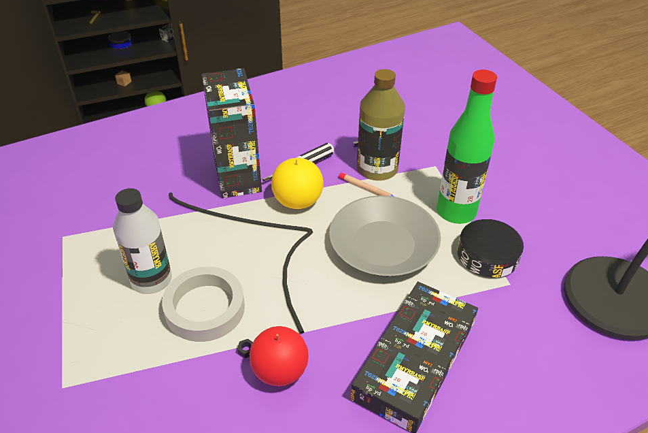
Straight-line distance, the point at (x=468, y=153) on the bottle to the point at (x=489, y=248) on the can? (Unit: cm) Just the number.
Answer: 13
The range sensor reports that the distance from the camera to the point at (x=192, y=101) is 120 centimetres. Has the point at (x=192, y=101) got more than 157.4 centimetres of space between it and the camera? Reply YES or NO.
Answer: NO
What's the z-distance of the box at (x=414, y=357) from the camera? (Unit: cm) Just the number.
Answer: 76.4
